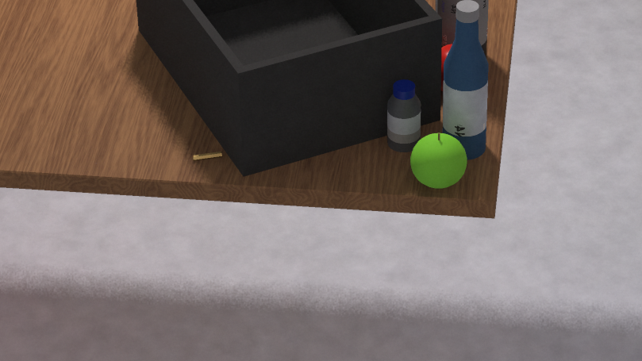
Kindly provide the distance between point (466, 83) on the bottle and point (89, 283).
1.23 m
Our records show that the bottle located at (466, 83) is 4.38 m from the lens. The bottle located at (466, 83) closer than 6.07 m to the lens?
yes
